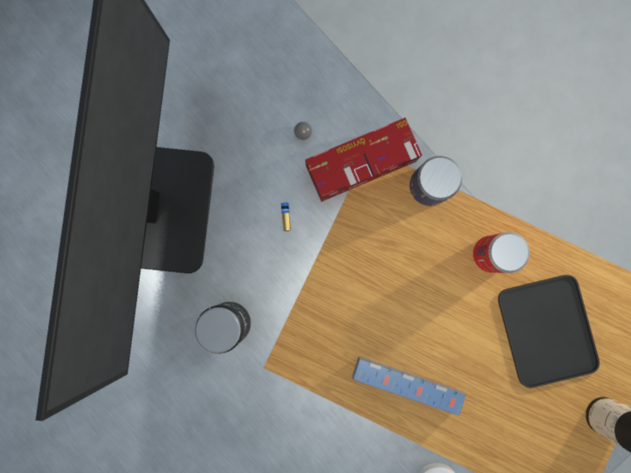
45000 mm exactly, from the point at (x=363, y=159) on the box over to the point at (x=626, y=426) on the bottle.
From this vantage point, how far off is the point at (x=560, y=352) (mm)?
1218 mm
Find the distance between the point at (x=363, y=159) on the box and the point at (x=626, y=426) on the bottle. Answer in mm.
That 45000 mm doesn't fit this picture. I'd estimate 586 mm.
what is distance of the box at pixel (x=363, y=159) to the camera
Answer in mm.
1163 mm
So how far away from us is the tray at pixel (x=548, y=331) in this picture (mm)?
1220 mm
